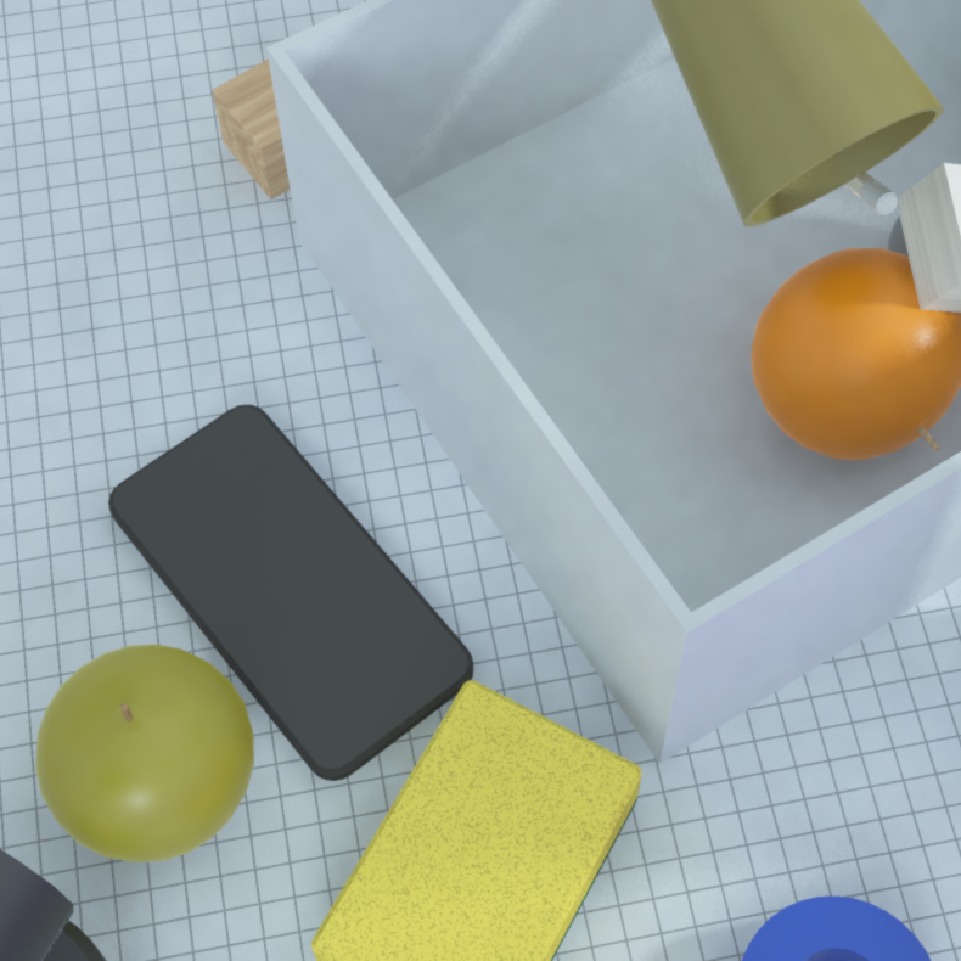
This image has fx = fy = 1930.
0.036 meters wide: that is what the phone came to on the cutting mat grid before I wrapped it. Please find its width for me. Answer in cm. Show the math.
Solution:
True size ≈ 3.6 cm (as stated)
So the width is 3.6 cm.
